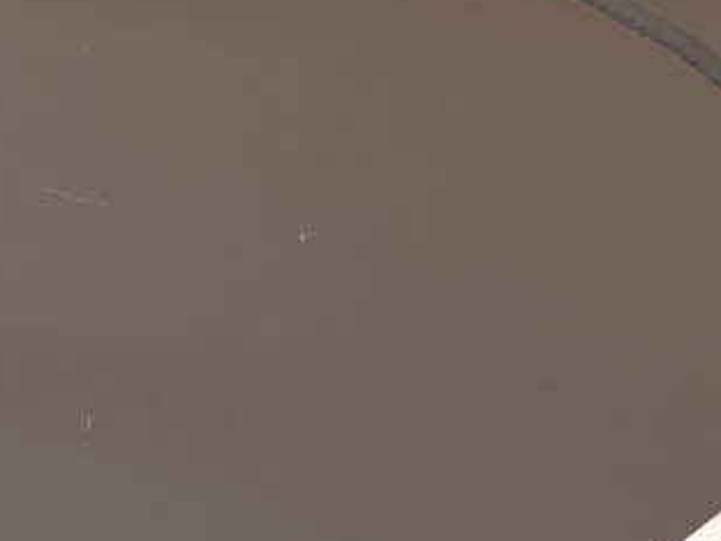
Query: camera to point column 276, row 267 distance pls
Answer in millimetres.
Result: 863 millimetres
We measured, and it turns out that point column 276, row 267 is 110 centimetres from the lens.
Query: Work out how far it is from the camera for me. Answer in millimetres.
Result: 1100 millimetres
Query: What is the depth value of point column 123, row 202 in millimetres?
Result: 1132 millimetres
